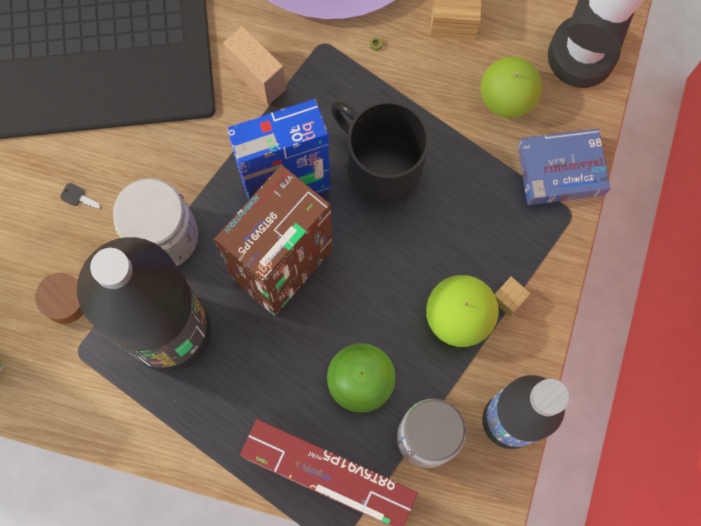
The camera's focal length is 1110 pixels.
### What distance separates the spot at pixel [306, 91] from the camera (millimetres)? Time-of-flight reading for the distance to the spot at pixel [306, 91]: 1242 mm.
1242

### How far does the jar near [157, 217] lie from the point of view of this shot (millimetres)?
1104

